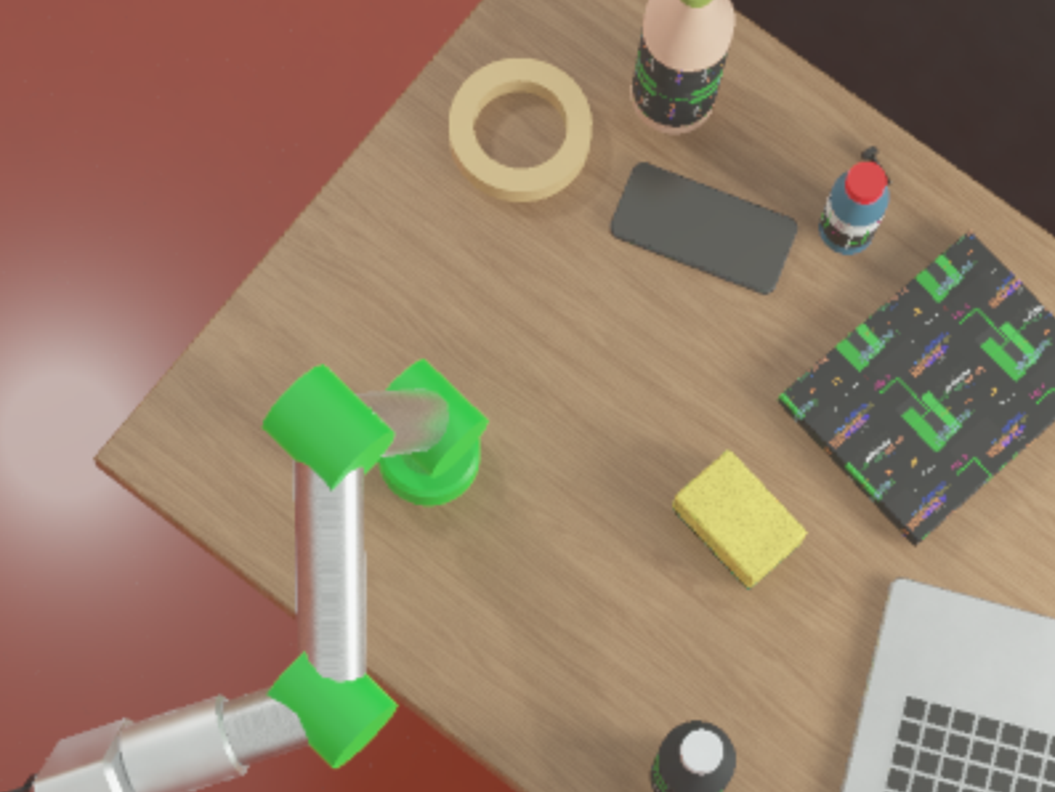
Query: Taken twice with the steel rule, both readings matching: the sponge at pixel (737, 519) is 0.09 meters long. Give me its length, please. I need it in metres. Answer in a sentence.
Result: It's 0.09 meters long.
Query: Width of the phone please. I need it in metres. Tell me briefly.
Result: 0.07 meters
